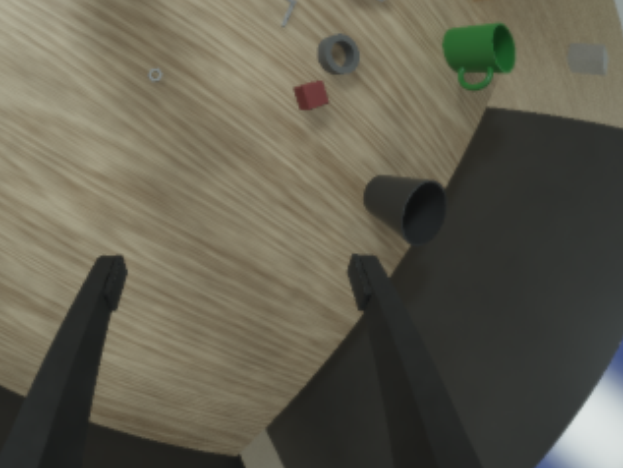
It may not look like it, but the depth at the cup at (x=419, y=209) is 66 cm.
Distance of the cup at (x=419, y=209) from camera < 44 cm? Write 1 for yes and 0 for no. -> 0
